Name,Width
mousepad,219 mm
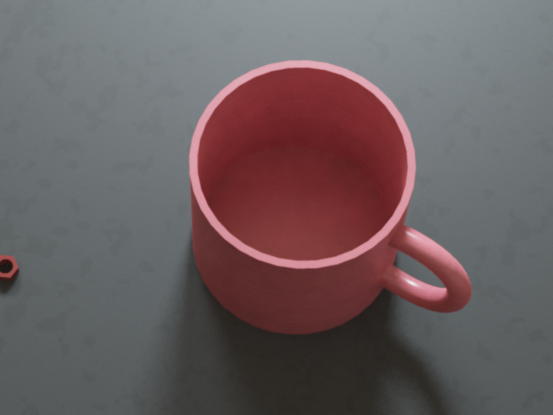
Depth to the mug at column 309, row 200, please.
I'd estimate 786 mm.
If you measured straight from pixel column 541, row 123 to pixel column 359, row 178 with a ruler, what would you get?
Close to 86 mm.
